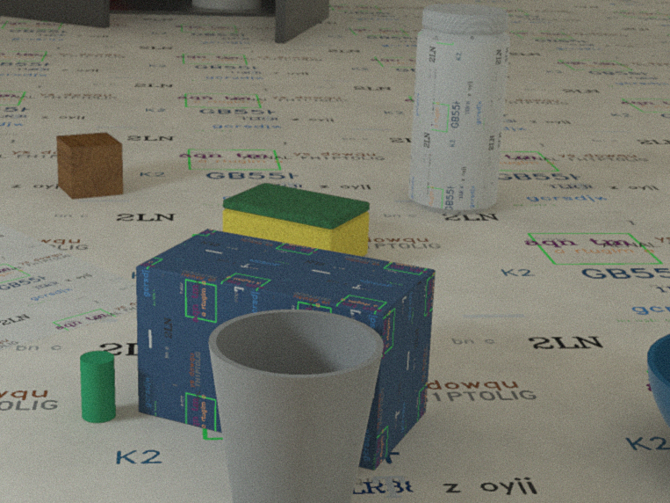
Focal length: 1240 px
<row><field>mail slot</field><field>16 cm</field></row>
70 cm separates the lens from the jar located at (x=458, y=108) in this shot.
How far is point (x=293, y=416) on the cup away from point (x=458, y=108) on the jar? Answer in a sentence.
It comes to 37 cm.

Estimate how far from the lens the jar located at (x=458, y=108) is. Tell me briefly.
70 cm.

